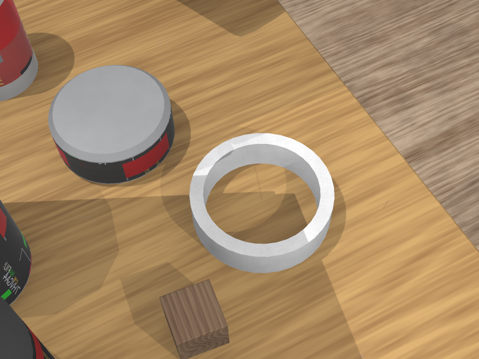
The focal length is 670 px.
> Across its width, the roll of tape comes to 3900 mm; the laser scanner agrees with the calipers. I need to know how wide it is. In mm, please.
About 92 mm, going by the photo. Is 3900 mm a typo?
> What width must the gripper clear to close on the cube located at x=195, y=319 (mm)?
roughly 31 mm
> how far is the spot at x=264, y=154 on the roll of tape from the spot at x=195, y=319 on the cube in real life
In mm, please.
roughly 136 mm
